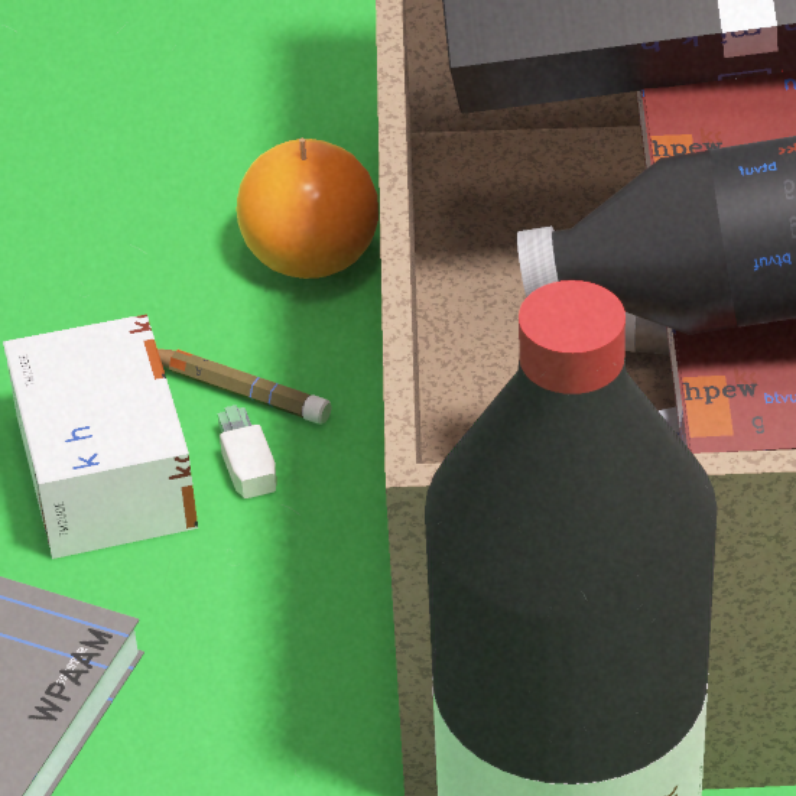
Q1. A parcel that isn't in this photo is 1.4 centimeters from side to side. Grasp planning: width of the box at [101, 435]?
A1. 5.9 centimeters or so.

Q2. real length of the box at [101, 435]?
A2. I'd put the box at [101, 435] at 9.3 centimeters.

